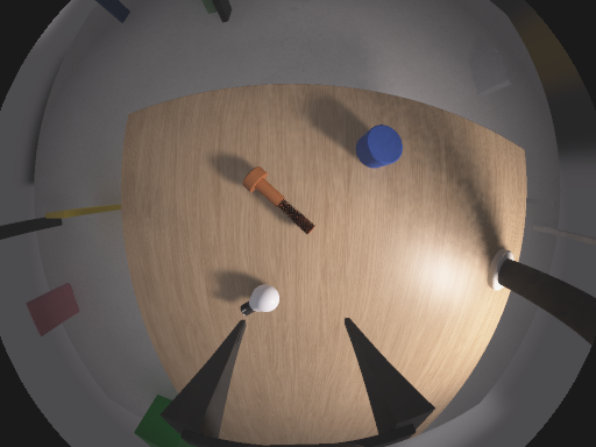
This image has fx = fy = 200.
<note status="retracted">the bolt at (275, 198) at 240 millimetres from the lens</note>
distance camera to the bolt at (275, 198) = 221 millimetres.
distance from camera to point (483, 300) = 273 millimetres.
